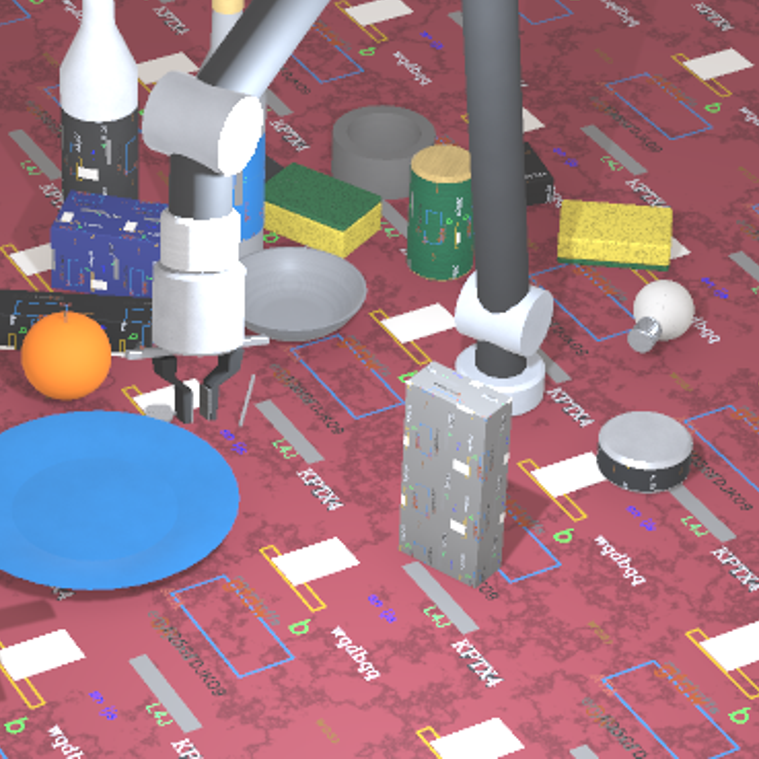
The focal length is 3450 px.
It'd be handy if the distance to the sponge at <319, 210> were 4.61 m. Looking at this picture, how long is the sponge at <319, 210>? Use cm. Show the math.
Distance: about 343.0 cm
Edges: (266, 190), (373, 232)
Apparent span = sqrt((373 - 266)^2 + (232 - 190)^2) = 115 px
Real span = distance * apparent span / focal length = 343.0 * 115 / 3450 = 11.4 cm
